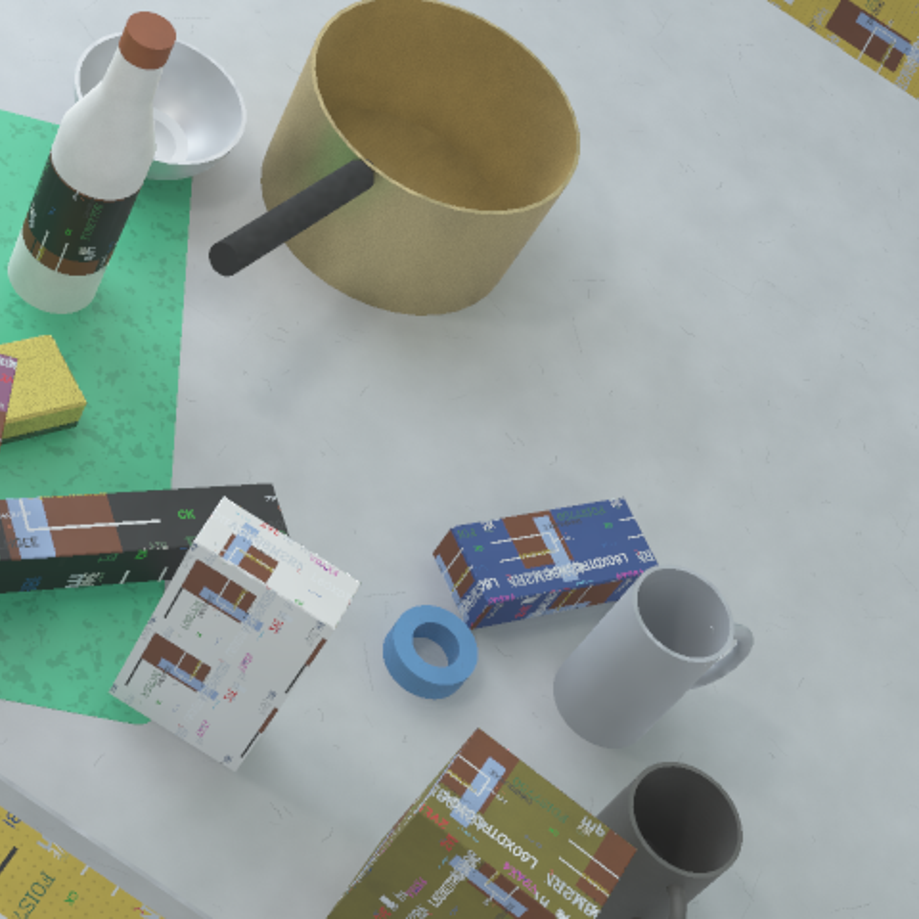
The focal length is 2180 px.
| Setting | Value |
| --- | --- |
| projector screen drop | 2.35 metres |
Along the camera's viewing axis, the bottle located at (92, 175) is 1.31 metres out.
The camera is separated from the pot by 1.64 metres.
